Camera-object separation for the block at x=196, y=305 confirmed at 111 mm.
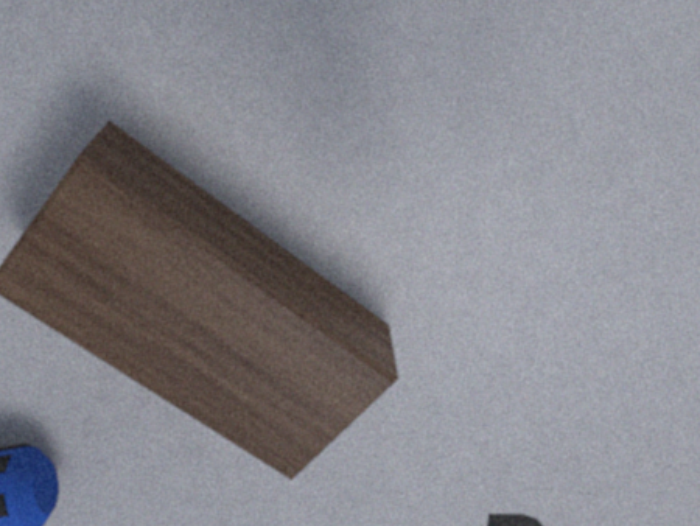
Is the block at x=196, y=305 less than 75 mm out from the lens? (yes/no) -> No
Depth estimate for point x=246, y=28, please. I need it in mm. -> 111
